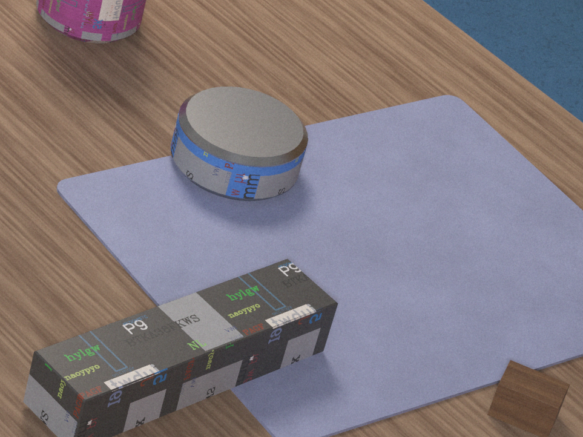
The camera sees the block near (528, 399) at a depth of 141 centimeters.
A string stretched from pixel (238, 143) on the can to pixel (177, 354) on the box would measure 22 centimeters.
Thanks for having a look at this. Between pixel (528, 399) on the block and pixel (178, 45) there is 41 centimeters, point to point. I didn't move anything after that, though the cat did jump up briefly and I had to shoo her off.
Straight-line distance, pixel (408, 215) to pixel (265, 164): 11 centimeters.
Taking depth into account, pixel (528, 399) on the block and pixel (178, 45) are 41 centimeters apart.
